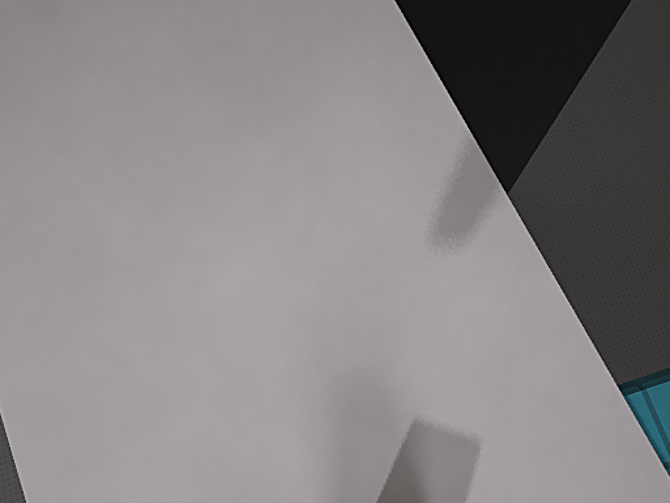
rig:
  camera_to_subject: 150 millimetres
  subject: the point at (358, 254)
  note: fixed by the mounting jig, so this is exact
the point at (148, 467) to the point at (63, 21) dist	137 millimetres
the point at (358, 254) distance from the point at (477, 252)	33 millimetres
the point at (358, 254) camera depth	150 millimetres
